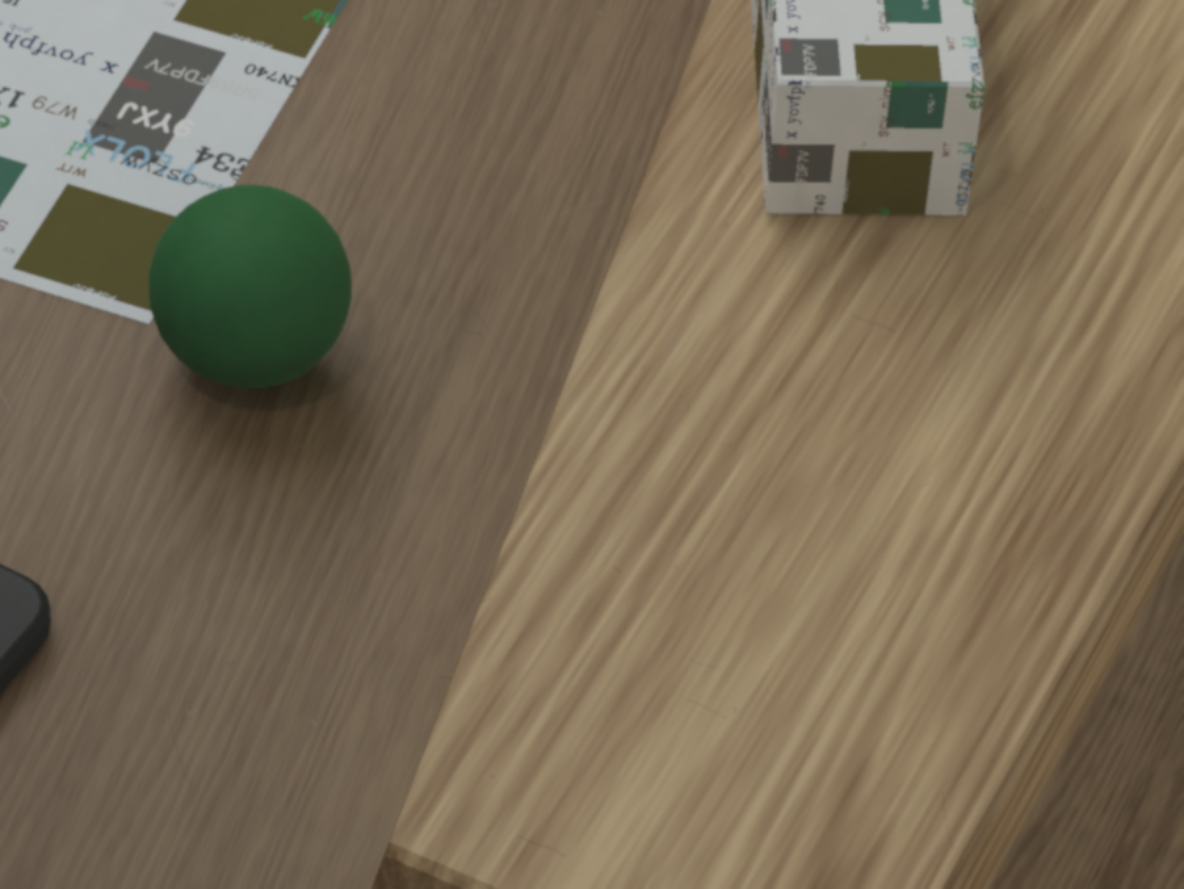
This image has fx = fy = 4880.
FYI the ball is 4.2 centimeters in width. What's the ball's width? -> 4.2 centimeters
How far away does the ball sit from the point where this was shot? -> About 100.9 centimeters
